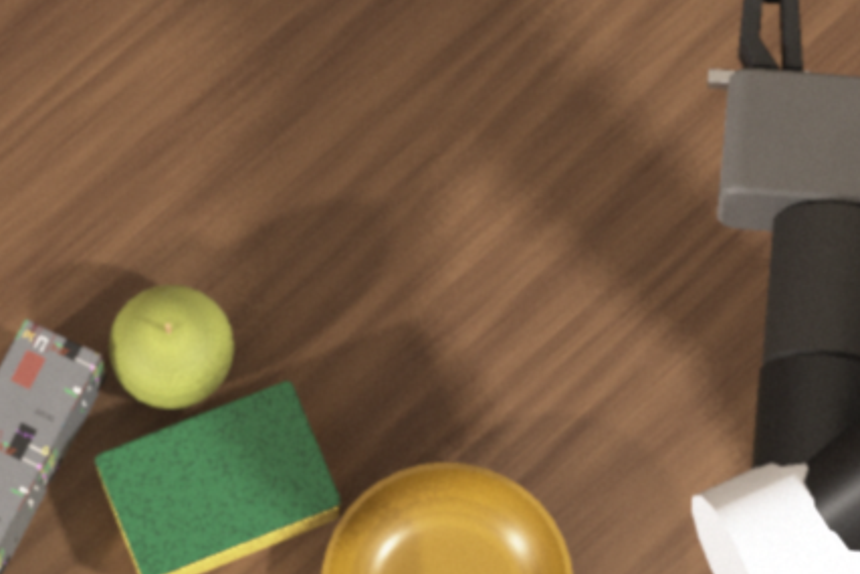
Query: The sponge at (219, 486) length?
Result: 10 centimetres.
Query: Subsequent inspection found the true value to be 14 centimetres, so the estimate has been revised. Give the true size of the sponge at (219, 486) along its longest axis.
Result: 14 centimetres.
